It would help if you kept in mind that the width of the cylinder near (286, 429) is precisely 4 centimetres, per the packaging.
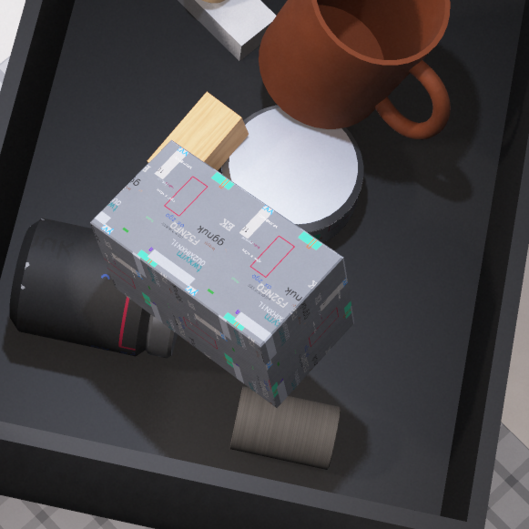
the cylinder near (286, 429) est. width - 4 centimetres
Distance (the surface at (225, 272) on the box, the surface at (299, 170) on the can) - 19 centimetres
